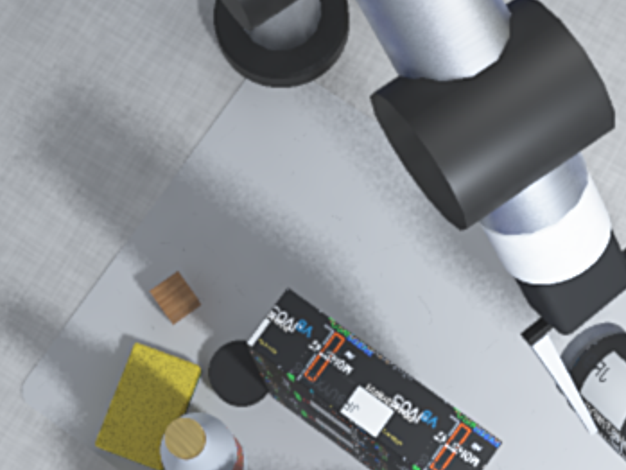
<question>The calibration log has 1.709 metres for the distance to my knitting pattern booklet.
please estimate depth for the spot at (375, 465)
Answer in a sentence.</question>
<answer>Along the camera's viewing axis, the spot at (375, 465) is 1.351 metres out.</answer>
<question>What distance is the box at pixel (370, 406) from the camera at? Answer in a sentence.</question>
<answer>The camera is separated from the box at pixel (370, 406) by 1.148 metres.</answer>
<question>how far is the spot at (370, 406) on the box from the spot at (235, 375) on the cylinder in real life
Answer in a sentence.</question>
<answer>In the real scene, the spot at (235, 375) on the cylinder and the spot at (370, 406) on the box are separated by 0.309 metres, point to point.</answer>
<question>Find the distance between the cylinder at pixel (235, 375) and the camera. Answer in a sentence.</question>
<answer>The distance between the lens and the cylinder at pixel (235, 375) is 1.437 metres.</answer>
